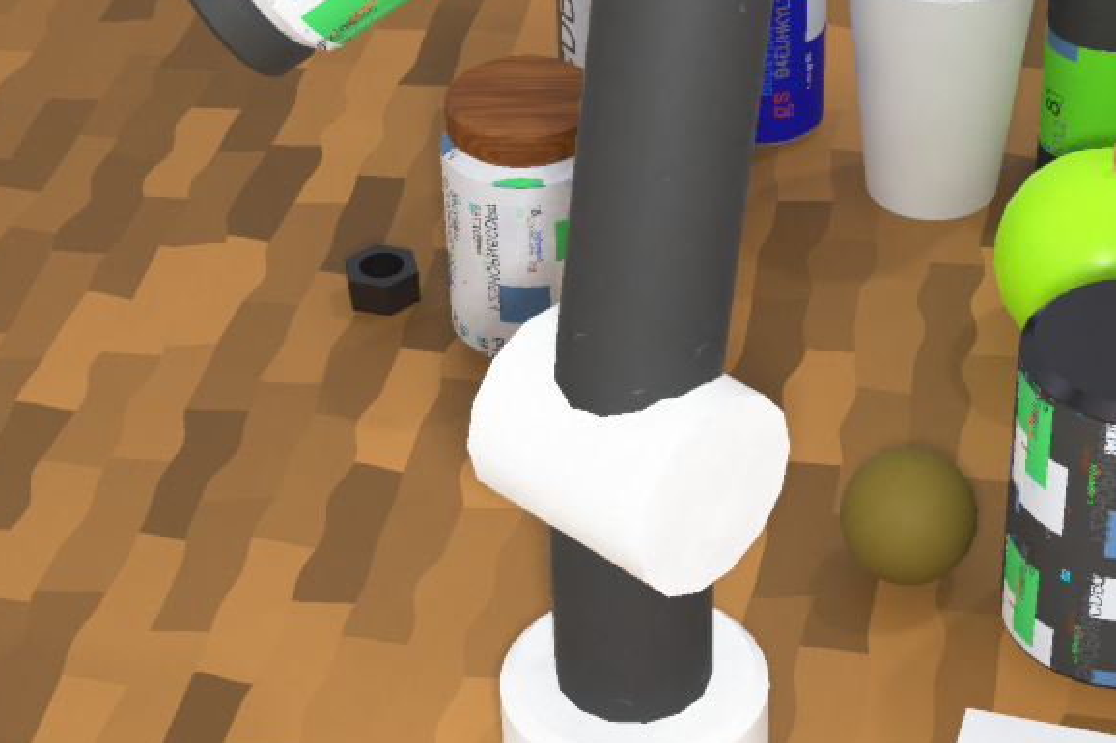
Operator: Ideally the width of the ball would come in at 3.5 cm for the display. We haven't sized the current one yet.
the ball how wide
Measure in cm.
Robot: Approximately 4.3 cm.
